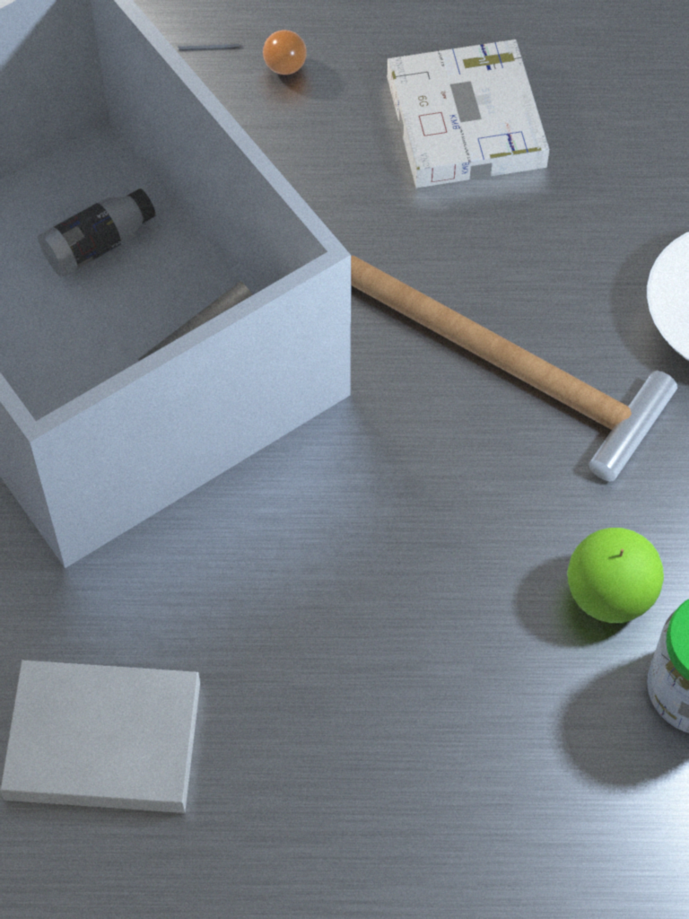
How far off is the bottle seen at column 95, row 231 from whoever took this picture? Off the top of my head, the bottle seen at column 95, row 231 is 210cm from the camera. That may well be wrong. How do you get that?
Real size ≈ 11.0 cm
Opposite edges: (47, 258), (150, 200)
Apparent size = √((150 - 47)² + (258 - 200)²) = 118 px
Focal length ≈ 2010 px
Distance = focal length · real size / apparent size = 2010 · 11.0 / 118 = 187.4 cm
